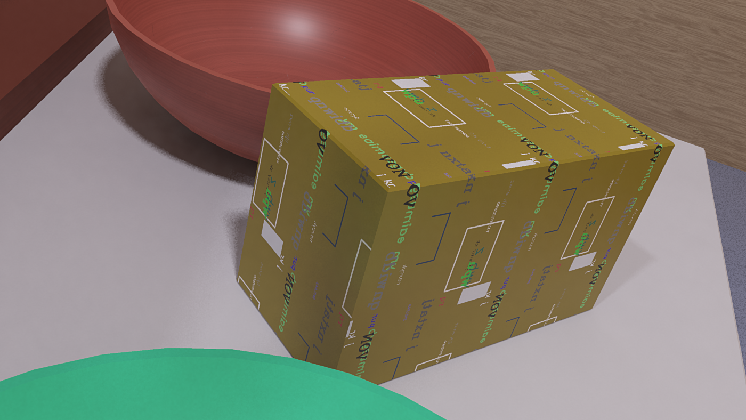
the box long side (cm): 14.2
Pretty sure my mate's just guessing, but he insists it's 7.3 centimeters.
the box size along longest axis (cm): 14.2
